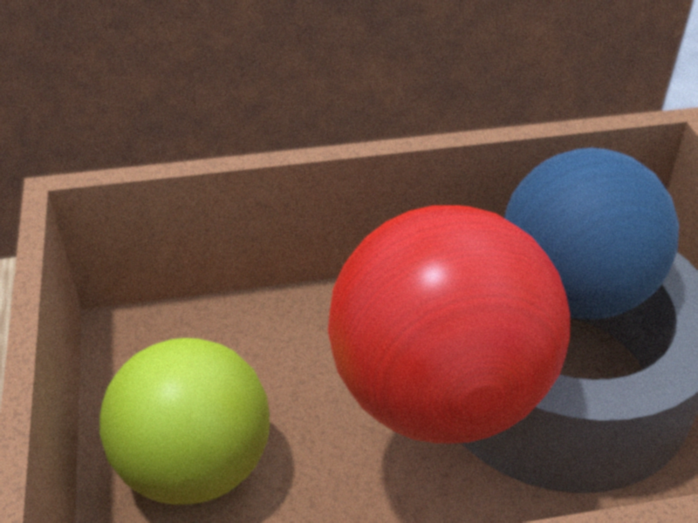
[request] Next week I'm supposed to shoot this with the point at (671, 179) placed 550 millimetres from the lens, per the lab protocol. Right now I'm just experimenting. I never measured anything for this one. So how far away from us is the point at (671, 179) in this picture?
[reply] 443 millimetres.
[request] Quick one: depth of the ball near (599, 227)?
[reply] 335 millimetres.
